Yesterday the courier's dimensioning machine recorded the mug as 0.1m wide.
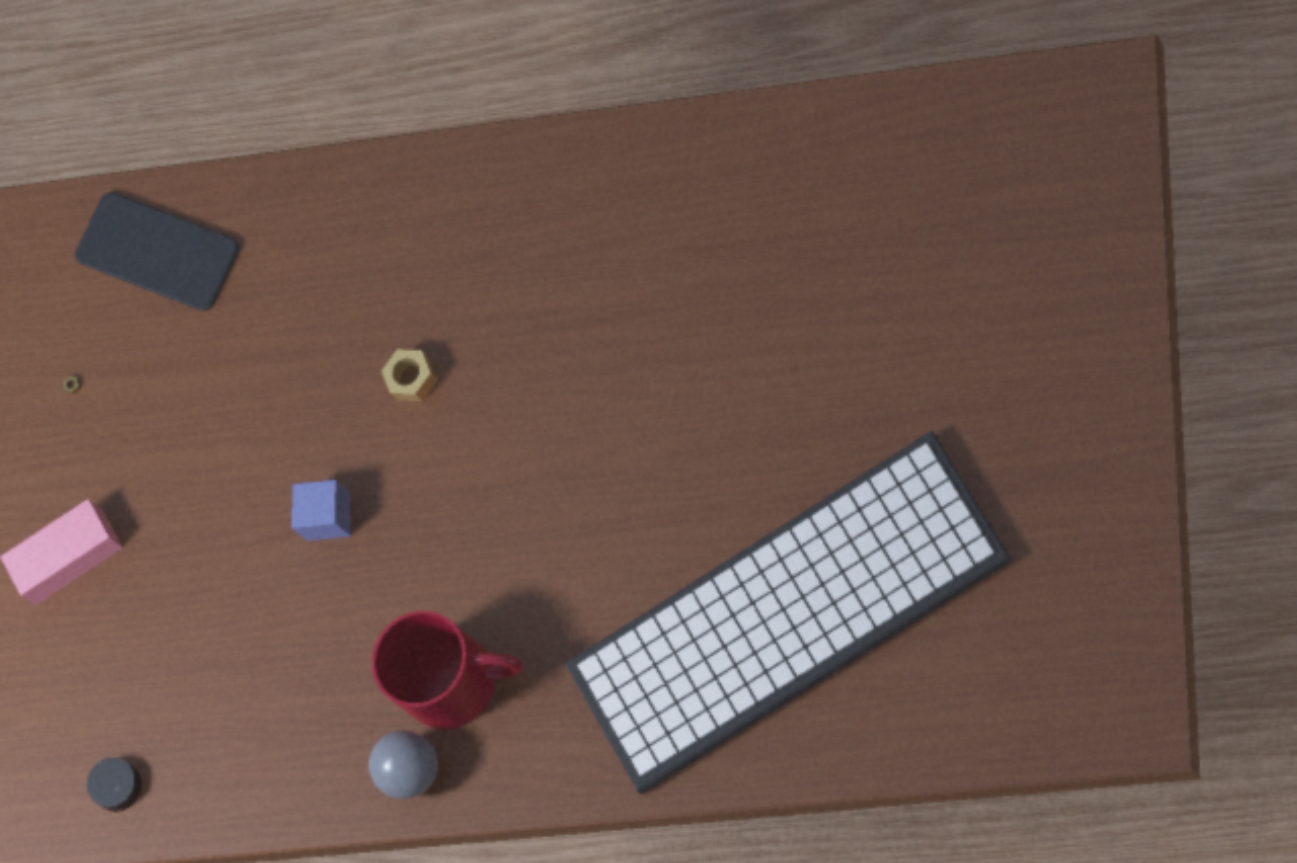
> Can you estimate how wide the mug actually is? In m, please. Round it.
0.1m
